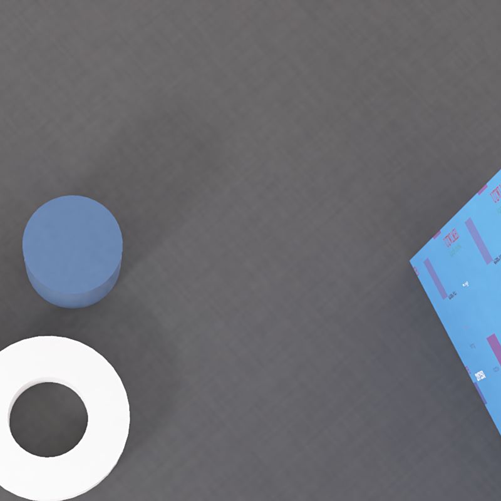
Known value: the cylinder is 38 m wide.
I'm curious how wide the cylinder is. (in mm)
That 38 m doesn't fit this picture. I'd estimate 38 mm.
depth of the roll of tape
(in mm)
730 mm
